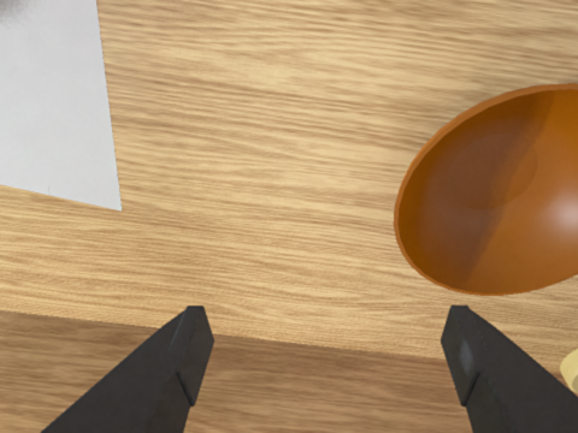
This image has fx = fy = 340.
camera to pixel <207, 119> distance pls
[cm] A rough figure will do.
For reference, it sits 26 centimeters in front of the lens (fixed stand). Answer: 26 centimeters from the camera.
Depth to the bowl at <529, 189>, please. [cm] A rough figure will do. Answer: It's 25 centimeters away.
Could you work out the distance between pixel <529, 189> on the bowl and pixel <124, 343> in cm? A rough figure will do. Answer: 65 centimeters
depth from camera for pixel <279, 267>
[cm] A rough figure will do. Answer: 34 centimeters from the camera.
